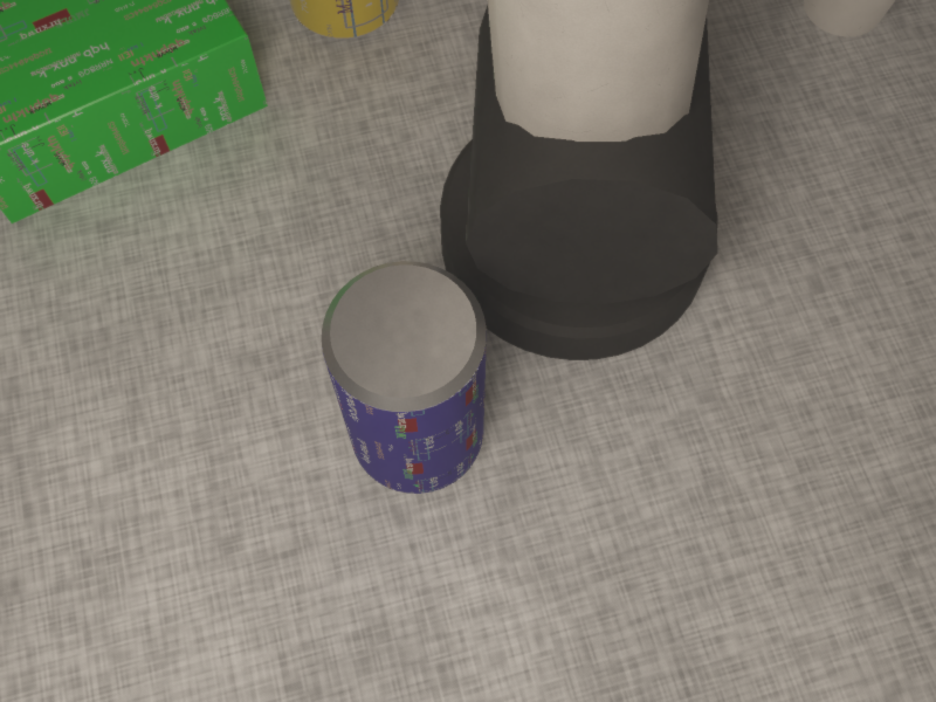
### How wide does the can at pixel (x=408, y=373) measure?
6.2 centimetres wide.

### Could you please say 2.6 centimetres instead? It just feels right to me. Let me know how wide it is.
About 6.2 centimetres.

